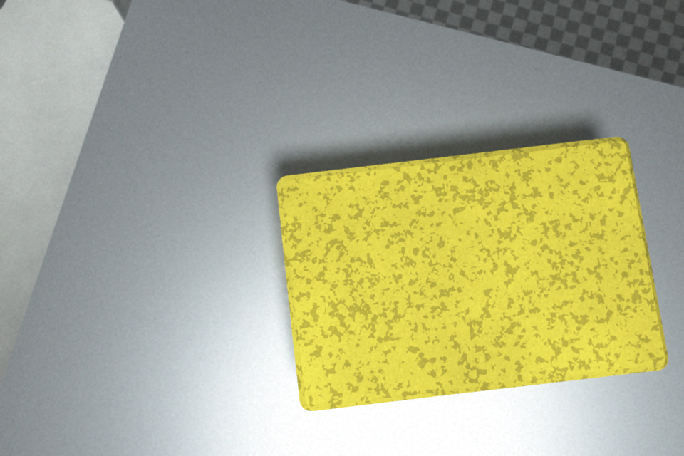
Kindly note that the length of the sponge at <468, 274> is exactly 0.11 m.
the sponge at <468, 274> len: 0.11 m
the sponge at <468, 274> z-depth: 0.19 m
